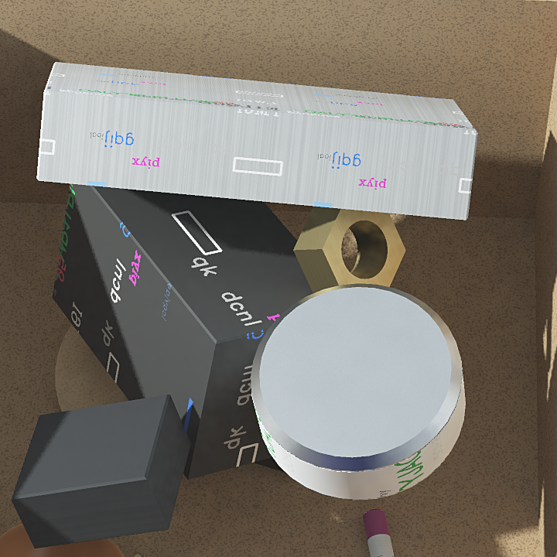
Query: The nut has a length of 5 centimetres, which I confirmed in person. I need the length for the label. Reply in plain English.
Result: It's 5 centimetres long.
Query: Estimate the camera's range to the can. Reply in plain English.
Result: It's 110.3 centimetres away.
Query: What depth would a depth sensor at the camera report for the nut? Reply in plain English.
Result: Depth: 114.6 centimetres.
